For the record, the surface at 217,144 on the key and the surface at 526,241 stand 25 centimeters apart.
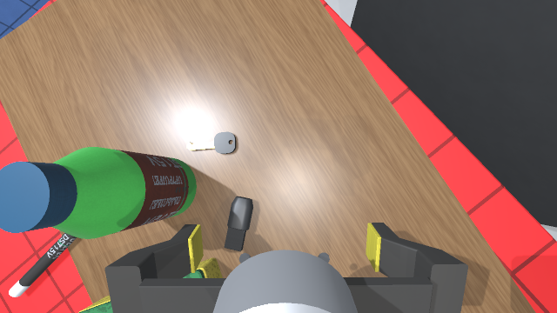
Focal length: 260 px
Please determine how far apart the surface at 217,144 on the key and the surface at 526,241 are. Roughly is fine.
25 centimeters
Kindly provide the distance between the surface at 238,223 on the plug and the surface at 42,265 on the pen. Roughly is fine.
18 centimeters
